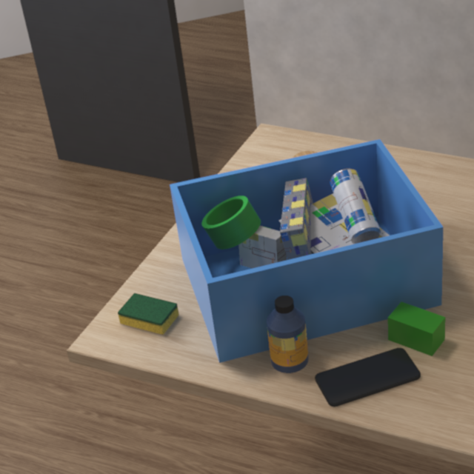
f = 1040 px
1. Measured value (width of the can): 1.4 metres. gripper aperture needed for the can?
I think there's been a mix-up: it looks like 0.05 metres, not 1.4 metres.
